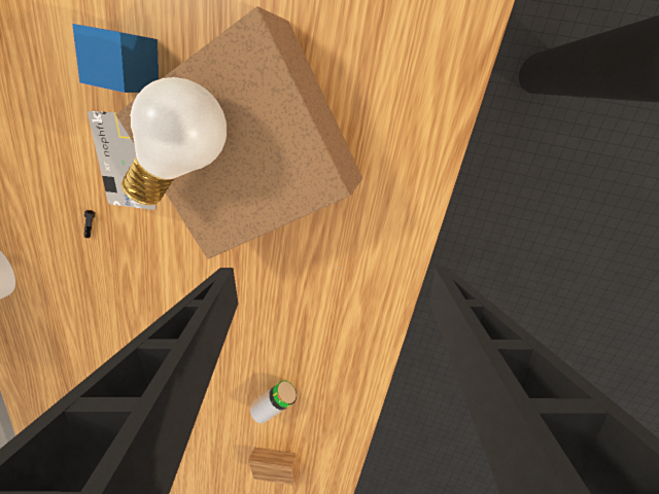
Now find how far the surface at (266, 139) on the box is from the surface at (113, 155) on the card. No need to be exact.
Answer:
7 in
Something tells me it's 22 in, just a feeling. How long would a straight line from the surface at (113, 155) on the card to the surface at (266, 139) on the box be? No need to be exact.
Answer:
7 in
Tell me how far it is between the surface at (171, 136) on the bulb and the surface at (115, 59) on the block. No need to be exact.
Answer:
5 in
